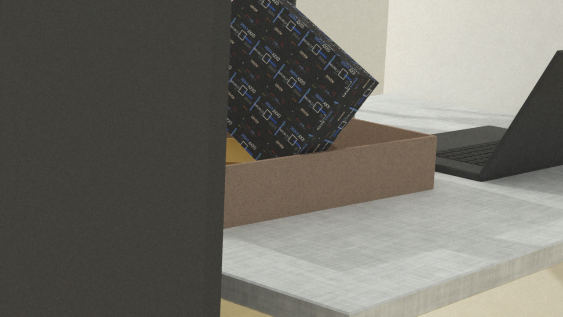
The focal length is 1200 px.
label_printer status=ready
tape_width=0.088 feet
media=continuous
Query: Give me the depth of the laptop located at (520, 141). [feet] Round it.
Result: Approximately 6 feet.
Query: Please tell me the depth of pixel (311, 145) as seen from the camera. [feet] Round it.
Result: Approximately 5 feet.
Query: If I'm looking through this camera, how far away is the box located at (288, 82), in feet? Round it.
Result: Approximately 5 feet.
